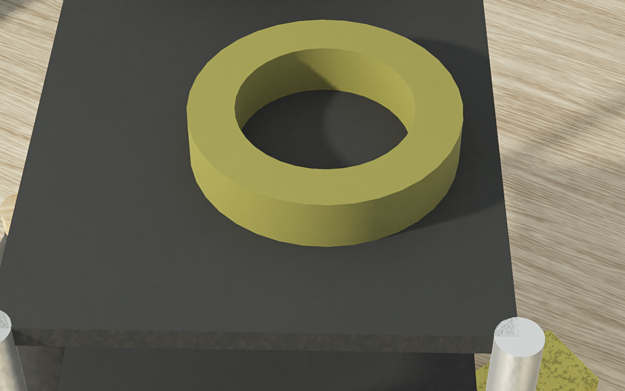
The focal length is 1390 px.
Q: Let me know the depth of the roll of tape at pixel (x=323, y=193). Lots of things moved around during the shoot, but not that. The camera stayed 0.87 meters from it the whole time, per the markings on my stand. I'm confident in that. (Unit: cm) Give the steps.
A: Distance from the camera ≈ 87.0 cm (given)
No estimate is needed, so the answer is 87.0 cm.
